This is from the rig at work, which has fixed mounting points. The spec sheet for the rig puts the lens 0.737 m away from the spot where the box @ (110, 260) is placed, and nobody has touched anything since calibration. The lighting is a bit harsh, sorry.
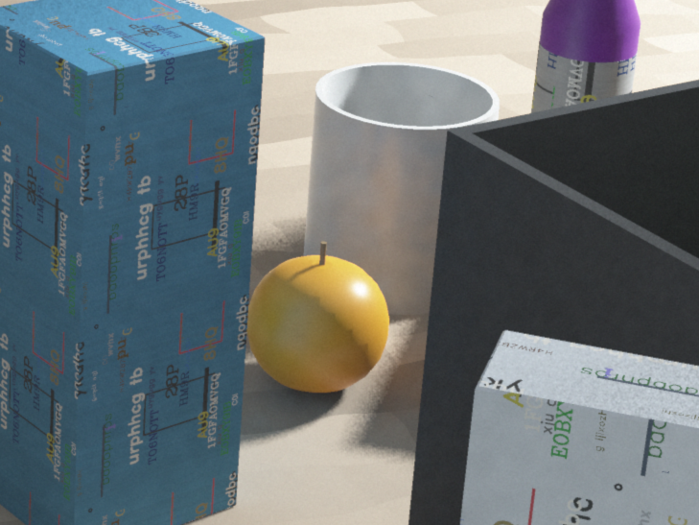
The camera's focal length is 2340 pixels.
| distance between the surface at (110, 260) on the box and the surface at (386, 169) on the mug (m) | 0.225 |
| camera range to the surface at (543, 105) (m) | 1.053 |
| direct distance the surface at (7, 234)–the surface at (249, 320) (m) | 0.149 |
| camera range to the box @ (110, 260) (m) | 0.737 |
